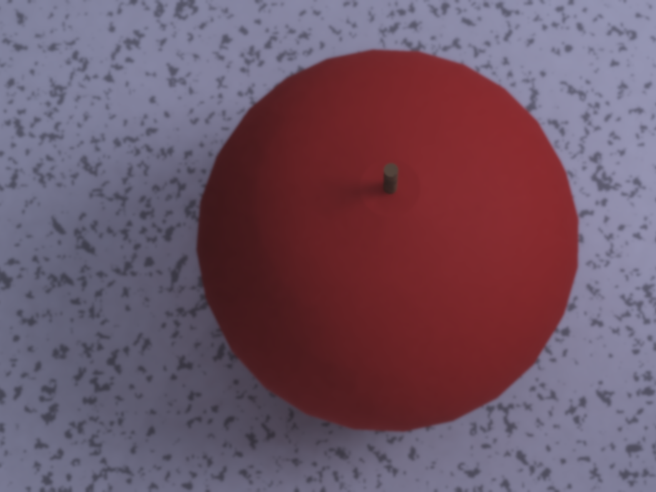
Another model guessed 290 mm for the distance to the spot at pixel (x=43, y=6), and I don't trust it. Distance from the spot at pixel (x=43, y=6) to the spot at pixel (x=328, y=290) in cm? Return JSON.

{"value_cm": 12.8}

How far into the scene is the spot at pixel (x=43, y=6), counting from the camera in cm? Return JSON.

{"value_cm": 37}

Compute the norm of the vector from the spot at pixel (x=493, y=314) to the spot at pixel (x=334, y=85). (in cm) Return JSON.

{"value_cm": 5.3}

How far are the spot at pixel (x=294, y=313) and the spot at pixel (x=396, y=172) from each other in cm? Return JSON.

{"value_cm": 3.4}

